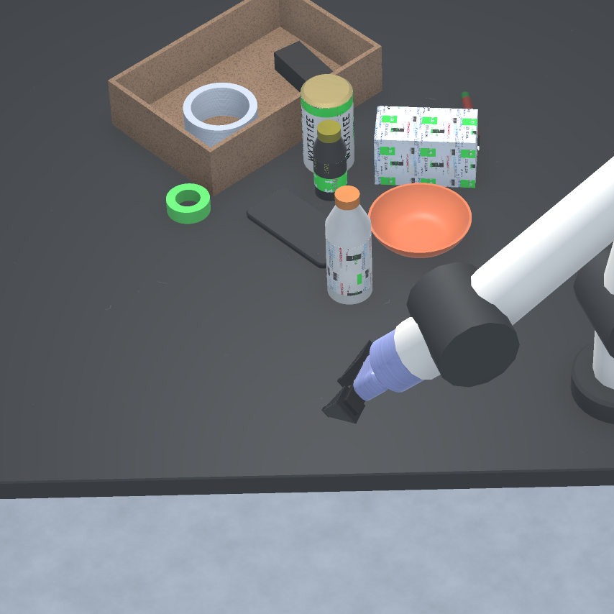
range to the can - 11.7 feet
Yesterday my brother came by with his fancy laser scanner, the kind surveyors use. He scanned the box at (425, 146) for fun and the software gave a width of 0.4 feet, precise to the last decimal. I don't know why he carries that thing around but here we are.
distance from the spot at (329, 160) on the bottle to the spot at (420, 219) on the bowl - 0.4 feet
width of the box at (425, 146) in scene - 0.4 feet
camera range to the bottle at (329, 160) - 10.9 feet
